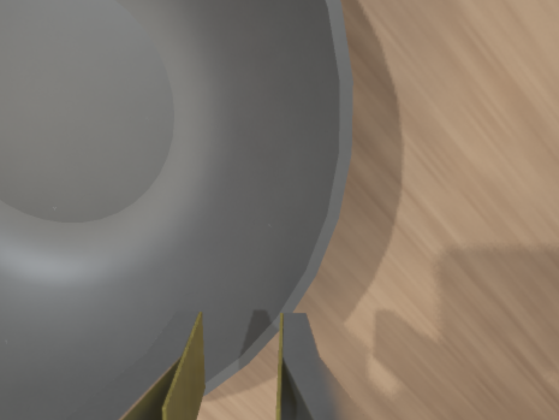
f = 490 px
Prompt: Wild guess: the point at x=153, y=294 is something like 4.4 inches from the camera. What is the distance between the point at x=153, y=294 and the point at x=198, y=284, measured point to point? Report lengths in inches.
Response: About 0.7 inches.

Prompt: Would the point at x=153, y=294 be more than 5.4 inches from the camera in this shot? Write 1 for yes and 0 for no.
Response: 1

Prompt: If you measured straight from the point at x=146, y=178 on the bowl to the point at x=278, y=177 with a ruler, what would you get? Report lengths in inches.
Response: Estimated: 2 inches.

